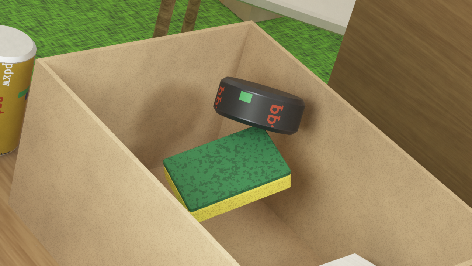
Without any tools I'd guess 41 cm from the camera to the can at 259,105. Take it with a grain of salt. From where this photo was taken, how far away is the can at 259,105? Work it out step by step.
True size ≈ 8.4 cm
Edges: (217, 93), (301, 118)
Size in pixels = √((301 - 217)² + (118 - 93)²) = 88 px
Focal length ≈ 1310 px
Depth = focal length × true size / size in pixels = 1310 × 8.4 / 88 = 125.0 cm
